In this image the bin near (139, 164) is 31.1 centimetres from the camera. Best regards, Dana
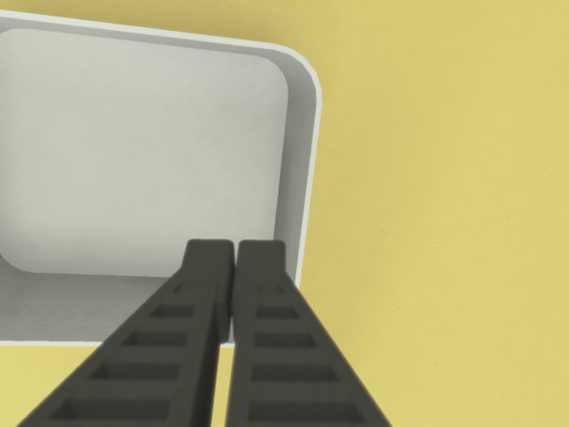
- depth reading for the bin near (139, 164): 31.1 centimetres
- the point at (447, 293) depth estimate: 37.9 centimetres
